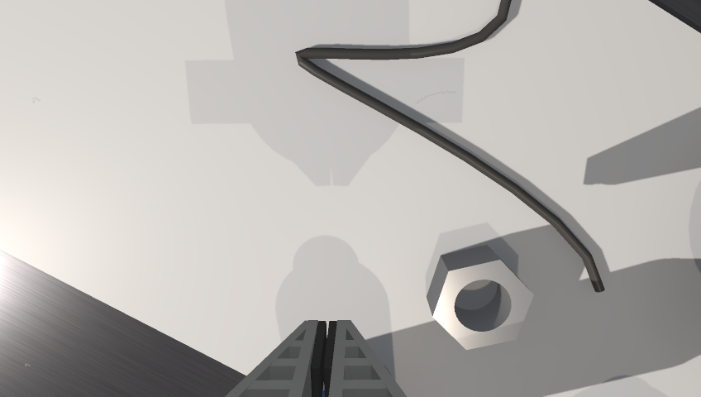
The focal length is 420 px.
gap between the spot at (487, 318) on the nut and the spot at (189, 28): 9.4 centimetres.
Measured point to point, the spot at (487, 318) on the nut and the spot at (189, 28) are 9.4 centimetres apart.
